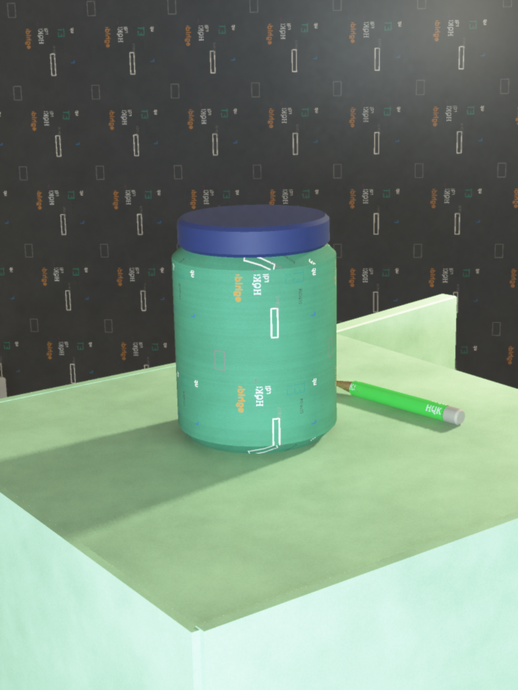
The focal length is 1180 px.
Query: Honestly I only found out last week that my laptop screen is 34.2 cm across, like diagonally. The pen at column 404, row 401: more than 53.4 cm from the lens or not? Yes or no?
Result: yes
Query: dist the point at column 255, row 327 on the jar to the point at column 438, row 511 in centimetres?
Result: Just about 12.6 cm.
